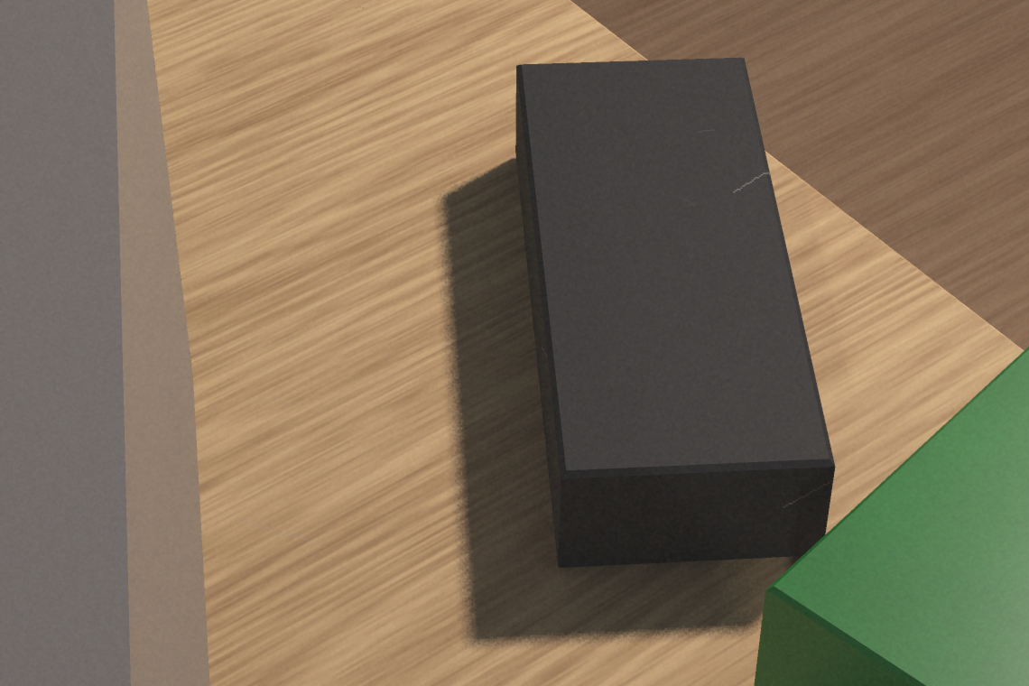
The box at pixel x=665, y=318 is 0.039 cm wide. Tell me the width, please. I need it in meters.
It looks closer to 0.039 meters, so I'd double-check that 0.039 cm.
